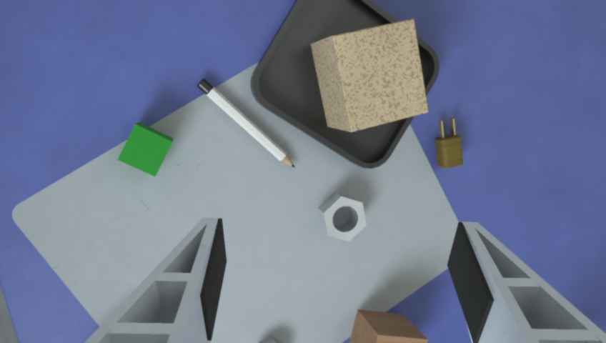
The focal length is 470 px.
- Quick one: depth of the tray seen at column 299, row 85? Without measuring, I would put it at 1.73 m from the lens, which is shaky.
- Around 0.42 m.
